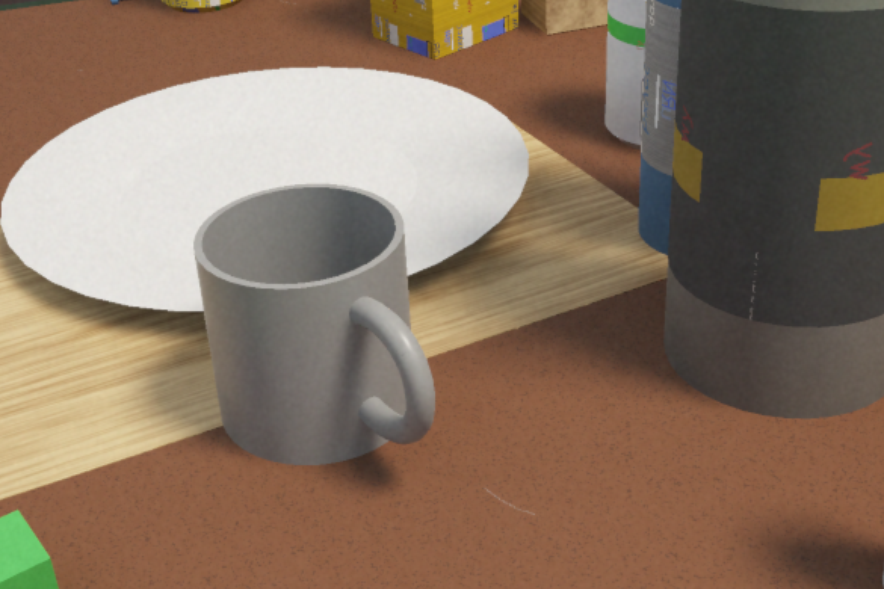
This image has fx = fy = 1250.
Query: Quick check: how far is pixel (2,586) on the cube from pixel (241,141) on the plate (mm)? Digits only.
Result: 354
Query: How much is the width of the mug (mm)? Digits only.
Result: 73
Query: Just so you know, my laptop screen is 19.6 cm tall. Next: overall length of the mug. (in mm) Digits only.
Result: 106
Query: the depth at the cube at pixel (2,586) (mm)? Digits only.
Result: 378
